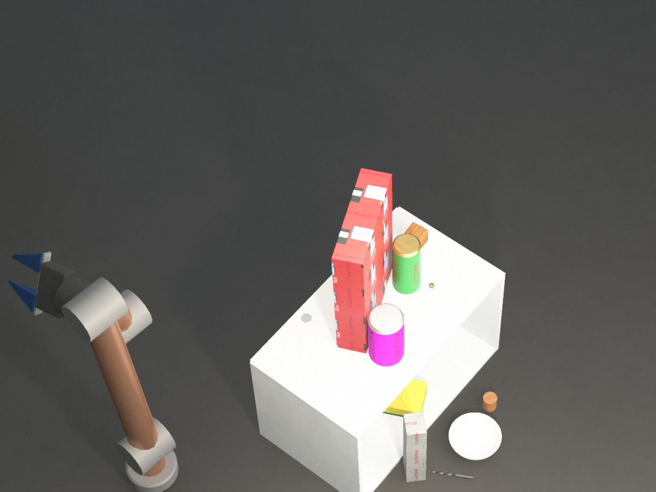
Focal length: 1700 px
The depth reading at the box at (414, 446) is 3.2 meters.
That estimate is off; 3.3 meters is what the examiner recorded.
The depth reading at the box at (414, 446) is 3.3 meters.
